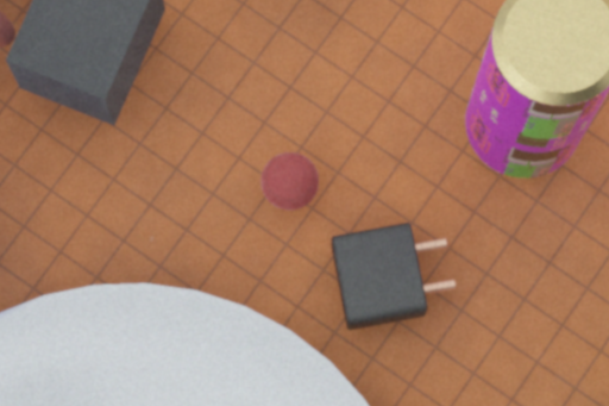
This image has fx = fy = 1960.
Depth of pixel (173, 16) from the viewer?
0.911 m
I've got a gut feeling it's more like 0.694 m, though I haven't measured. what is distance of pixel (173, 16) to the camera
0.911 m
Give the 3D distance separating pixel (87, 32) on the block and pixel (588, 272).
0.248 m
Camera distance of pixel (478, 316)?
0.881 m
